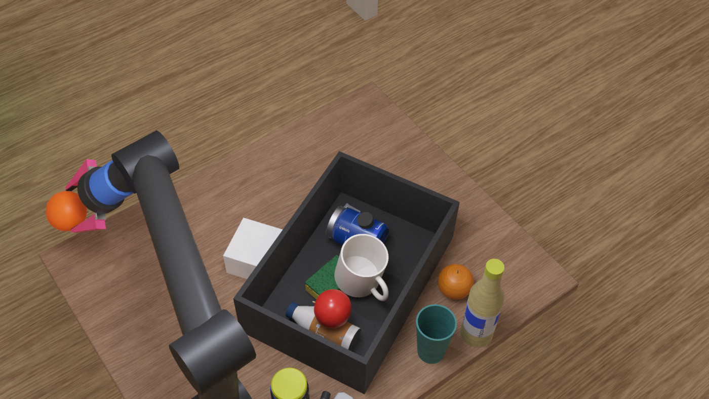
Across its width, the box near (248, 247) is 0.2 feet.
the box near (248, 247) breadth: 0.2 feet
